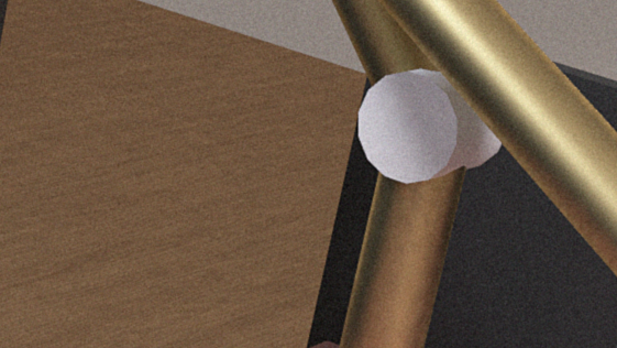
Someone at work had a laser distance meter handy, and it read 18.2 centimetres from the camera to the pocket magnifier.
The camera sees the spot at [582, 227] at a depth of 103.2 centimetres.
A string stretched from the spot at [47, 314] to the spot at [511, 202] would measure 229.3 centimetres.
